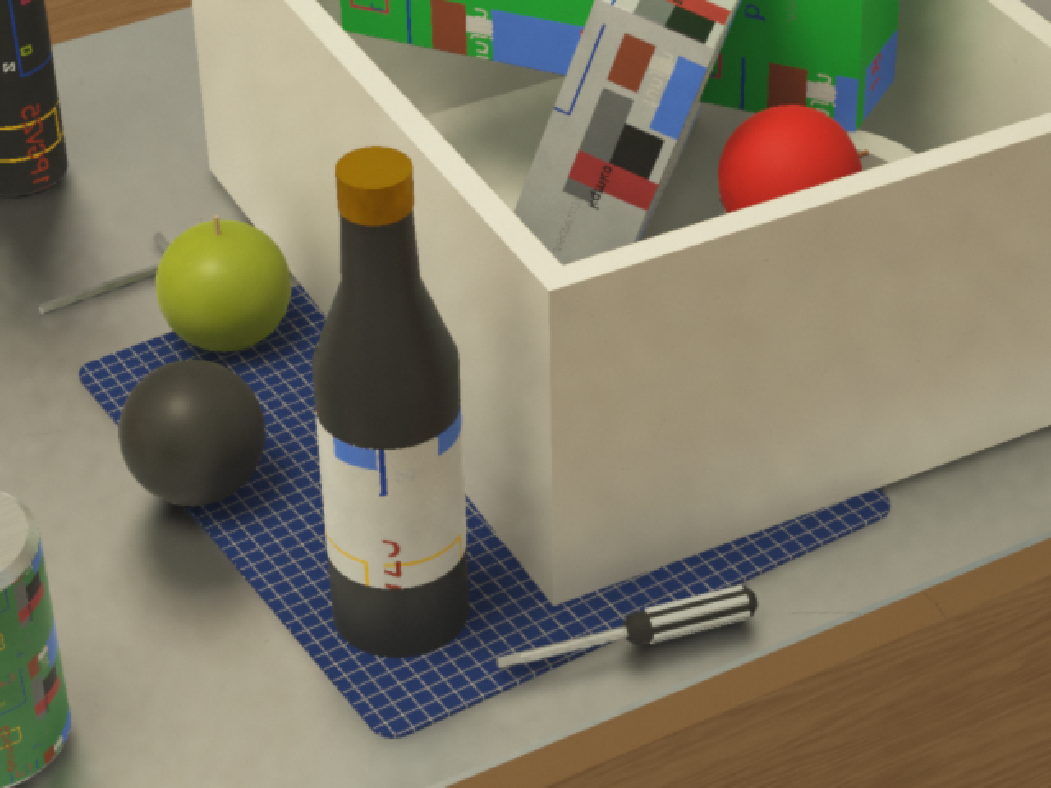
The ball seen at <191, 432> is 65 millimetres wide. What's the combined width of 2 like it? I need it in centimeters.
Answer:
13 centimetres.
